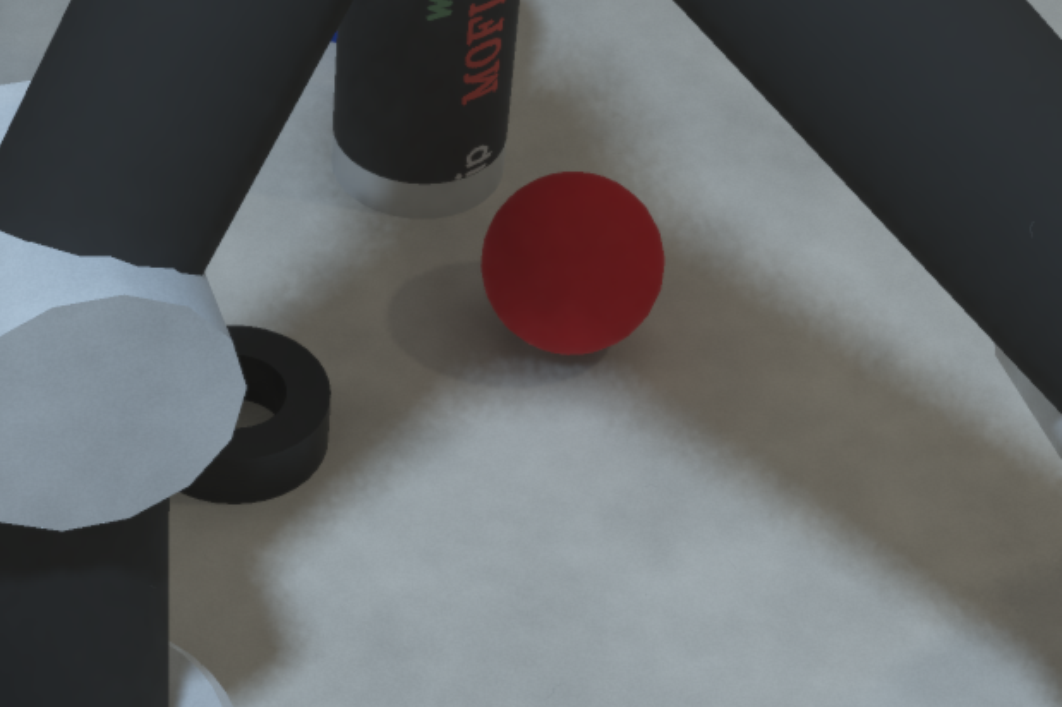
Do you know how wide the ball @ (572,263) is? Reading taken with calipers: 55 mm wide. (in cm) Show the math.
True span = 5.5 cm (from the question)
No estimate is needed, so the answer is 5.5 cm.
